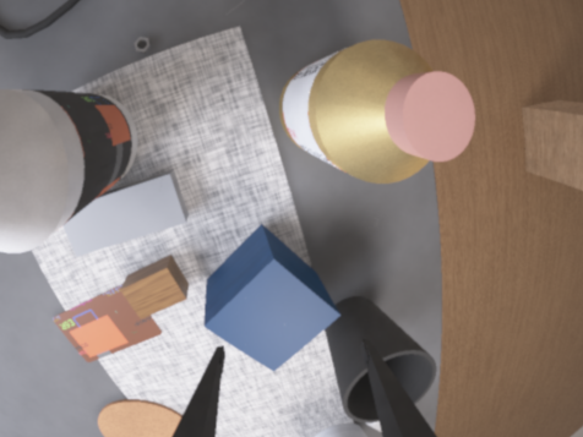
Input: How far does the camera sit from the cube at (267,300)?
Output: 19.2 centimetres.
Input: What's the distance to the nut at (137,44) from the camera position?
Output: 18.3 centimetres.
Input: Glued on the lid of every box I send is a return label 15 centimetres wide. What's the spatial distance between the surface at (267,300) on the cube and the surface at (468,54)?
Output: 122.6 centimetres.
